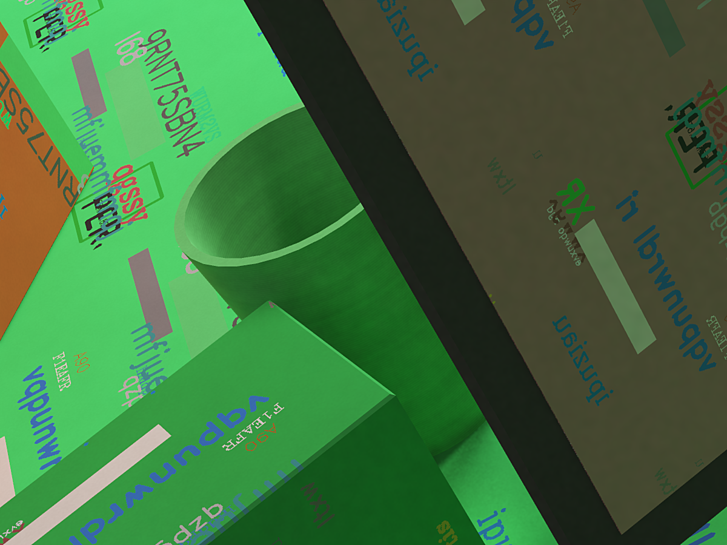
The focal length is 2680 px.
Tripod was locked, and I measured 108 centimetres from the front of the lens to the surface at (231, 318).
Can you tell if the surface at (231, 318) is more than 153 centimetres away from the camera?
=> no
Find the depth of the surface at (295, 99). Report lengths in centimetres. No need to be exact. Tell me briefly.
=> 119 centimetres.
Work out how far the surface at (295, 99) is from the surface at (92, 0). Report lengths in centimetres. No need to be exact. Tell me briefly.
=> Straight line: 21 centimetres.
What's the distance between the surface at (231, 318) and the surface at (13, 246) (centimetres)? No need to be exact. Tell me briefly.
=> It comes to 13 centimetres.
